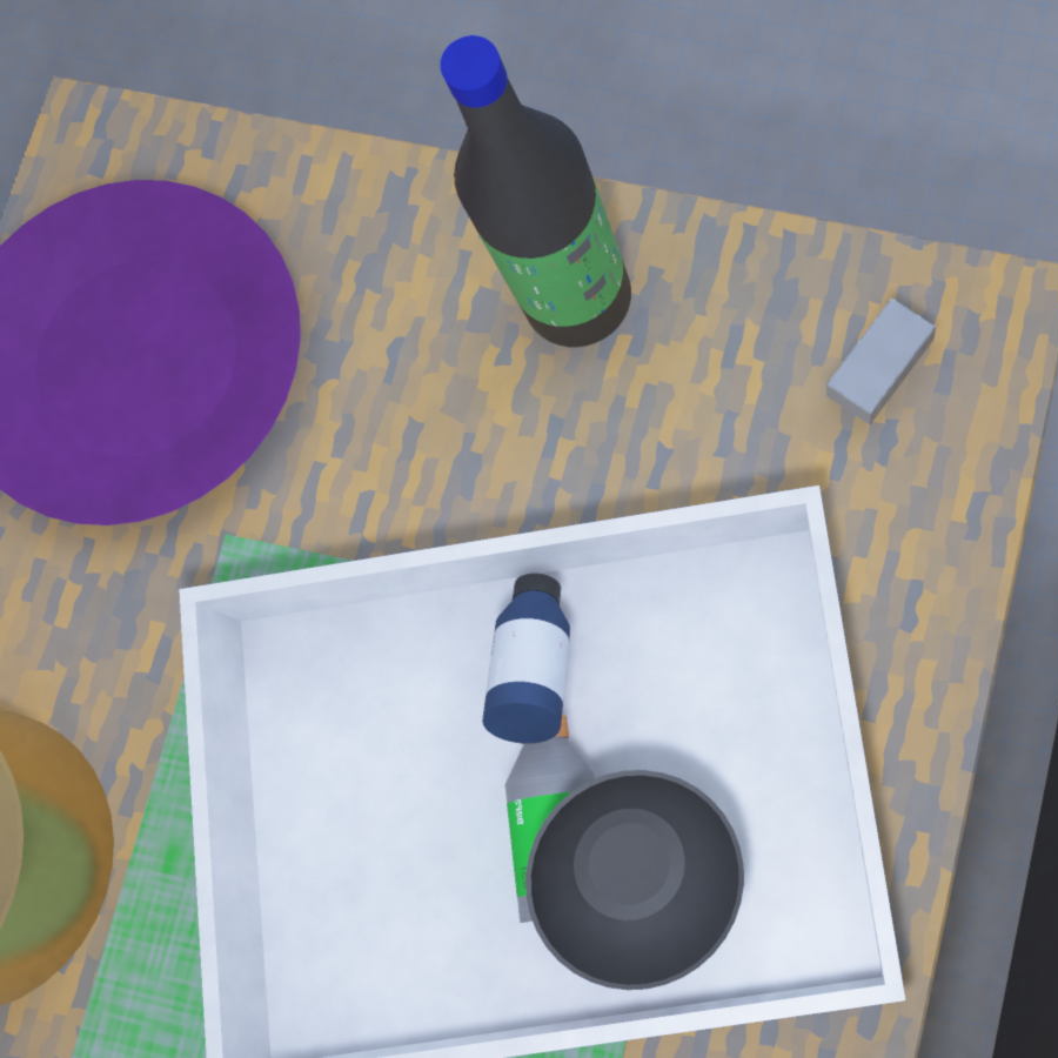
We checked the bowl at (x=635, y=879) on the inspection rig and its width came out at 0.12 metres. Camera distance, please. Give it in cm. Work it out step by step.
Real size ~ 12.0 cm (as stated)
Edges: (526, 879), (743, 879)
Size in the image = 743 - 526 = 217 px
Focal length ~ 1490 px
Depth = focal length * real size / size in the image = 1490 * 12.0 / 217 = 82.4 cm
